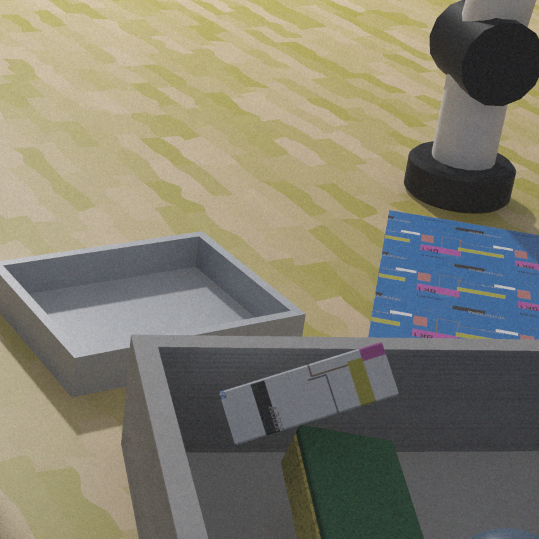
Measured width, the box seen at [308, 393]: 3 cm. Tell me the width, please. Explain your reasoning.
True size ~ 3.0 cm (from the question)
Answer: 3.0 cm
